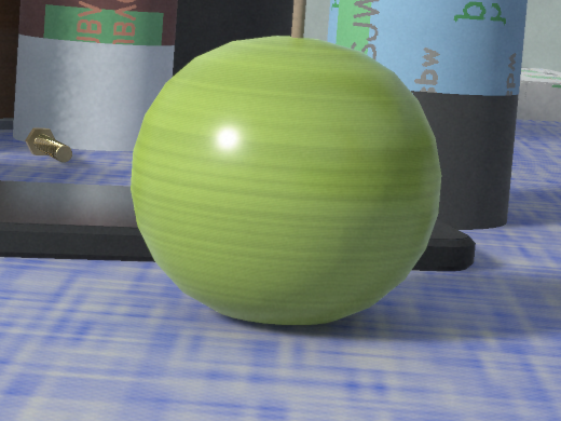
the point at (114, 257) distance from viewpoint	15.4 inches
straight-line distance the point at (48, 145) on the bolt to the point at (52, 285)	8.5 inches
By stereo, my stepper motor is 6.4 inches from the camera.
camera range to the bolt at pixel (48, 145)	22.3 inches
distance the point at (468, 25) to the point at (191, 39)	10.3 inches
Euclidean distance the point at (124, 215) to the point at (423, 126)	4.3 inches
